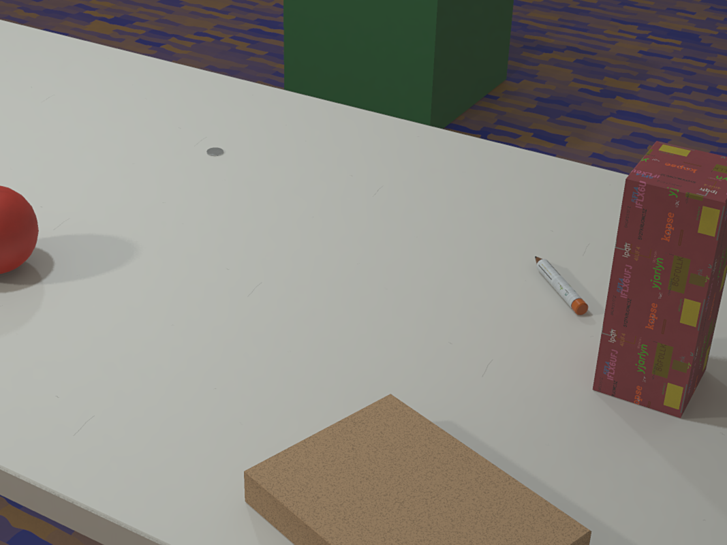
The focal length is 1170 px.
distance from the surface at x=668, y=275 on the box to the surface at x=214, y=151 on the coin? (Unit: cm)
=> 59 centimetres.
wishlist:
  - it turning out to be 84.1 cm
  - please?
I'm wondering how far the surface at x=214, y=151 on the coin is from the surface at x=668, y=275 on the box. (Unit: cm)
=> 59 centimetres.
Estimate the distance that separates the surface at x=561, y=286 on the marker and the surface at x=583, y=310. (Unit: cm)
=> 3.4 centimetres.
